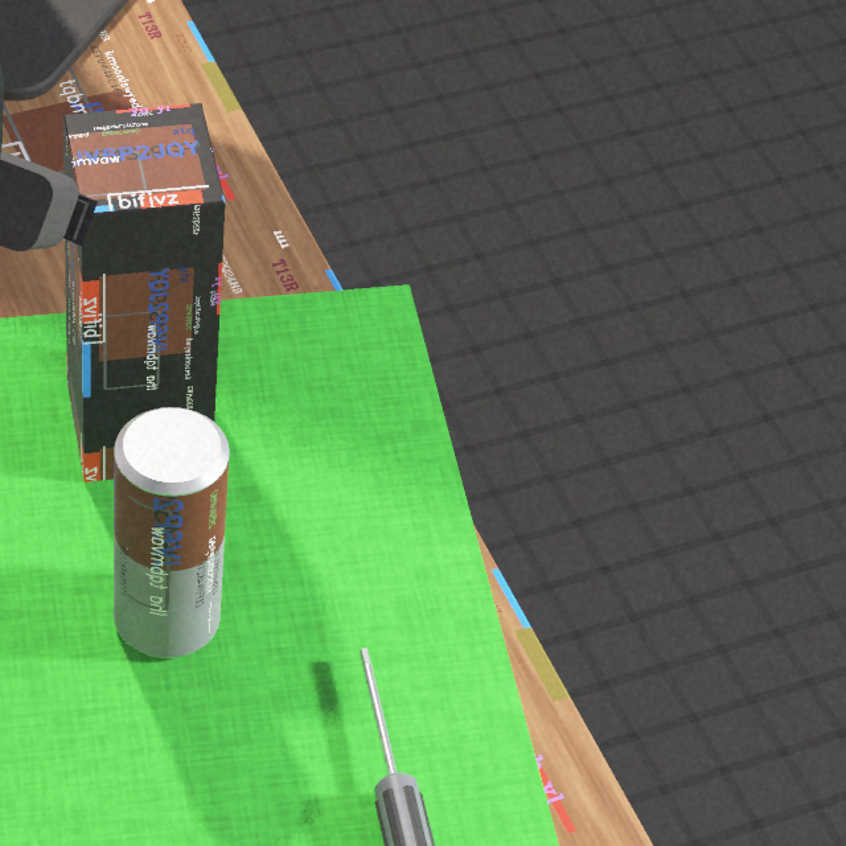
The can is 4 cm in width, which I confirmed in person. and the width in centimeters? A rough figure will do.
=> 4 cm
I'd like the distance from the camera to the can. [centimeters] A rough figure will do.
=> about 94 cm
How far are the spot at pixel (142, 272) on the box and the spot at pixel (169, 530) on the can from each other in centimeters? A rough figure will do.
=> about 10 cm
